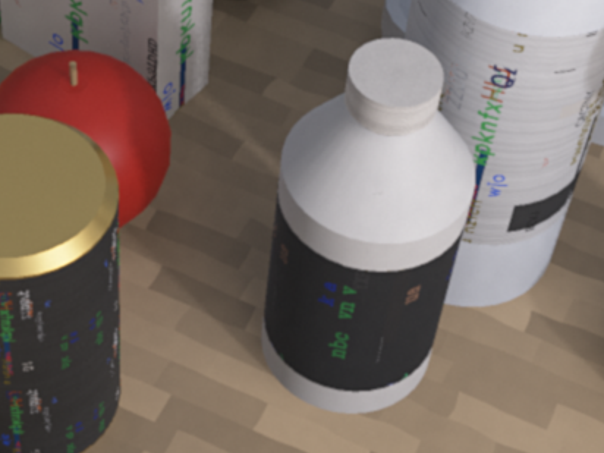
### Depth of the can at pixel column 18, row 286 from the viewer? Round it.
about 0.47 metres

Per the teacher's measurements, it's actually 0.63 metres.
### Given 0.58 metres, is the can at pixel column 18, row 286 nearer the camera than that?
nope

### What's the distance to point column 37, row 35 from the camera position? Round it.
about 0.9 metres

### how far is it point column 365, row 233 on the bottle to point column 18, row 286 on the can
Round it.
about 0.15 metres

